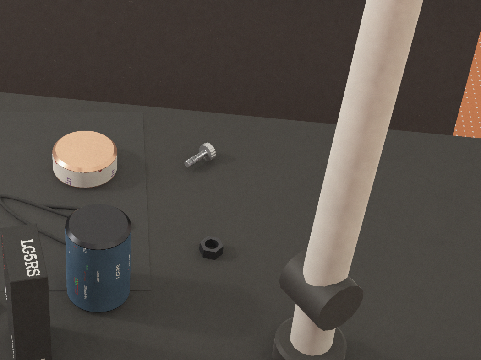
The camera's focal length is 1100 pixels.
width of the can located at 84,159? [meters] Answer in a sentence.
It's about 0.08 m across.
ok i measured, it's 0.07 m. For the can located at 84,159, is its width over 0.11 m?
no
